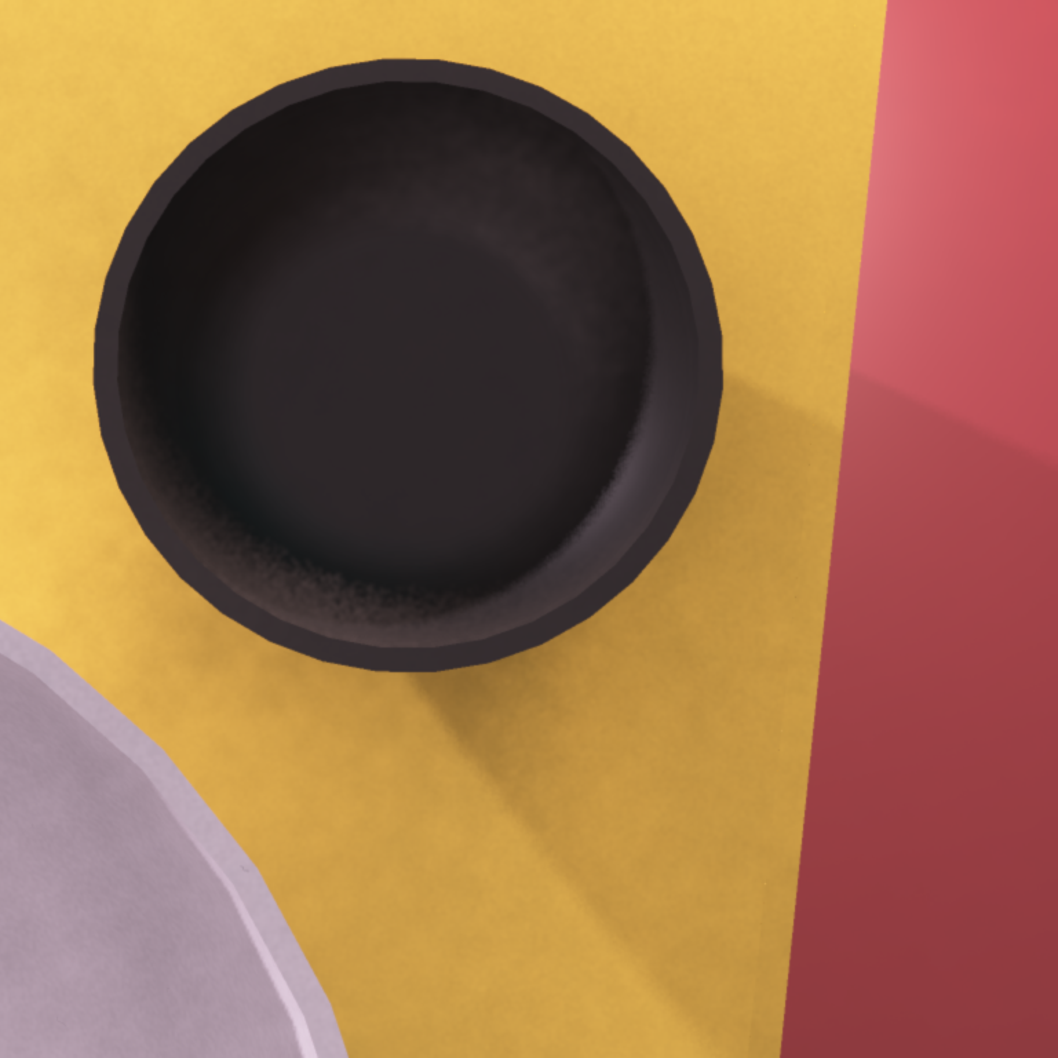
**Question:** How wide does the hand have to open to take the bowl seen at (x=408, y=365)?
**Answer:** approx. 77 mm

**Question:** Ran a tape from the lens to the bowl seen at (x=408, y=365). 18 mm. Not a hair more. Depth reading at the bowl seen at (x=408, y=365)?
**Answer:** About 358 mm, going by the photo. Is 18 mm a typo?

